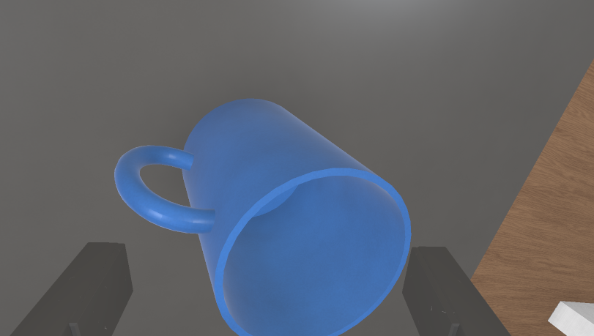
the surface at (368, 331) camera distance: 36 cm
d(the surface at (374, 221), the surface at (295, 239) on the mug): 6 cm
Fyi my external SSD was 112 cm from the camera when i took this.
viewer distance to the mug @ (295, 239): 23 cm
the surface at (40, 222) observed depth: 21 cm
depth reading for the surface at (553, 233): 177 cm
